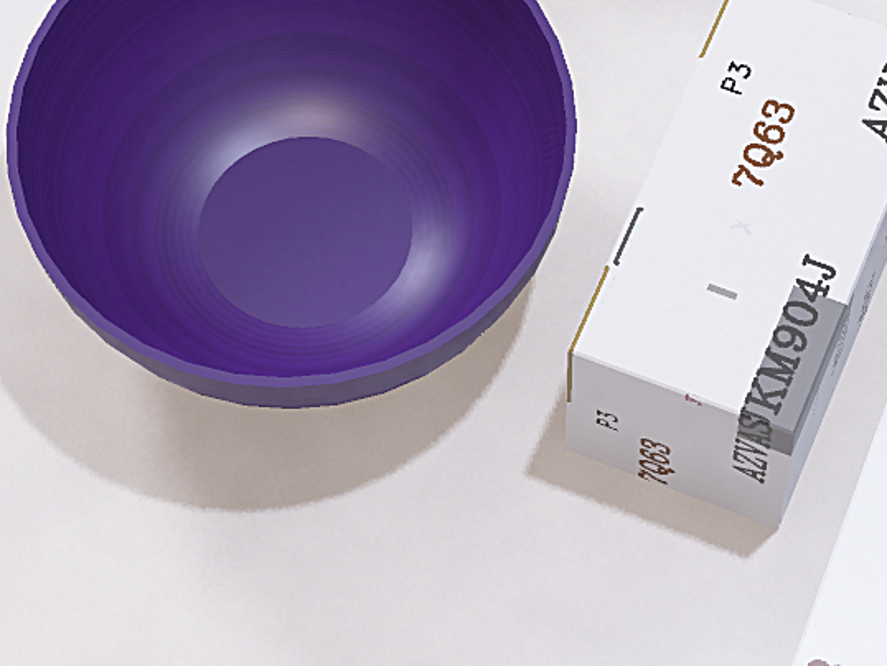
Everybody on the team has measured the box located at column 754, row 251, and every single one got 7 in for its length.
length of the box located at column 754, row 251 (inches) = 7
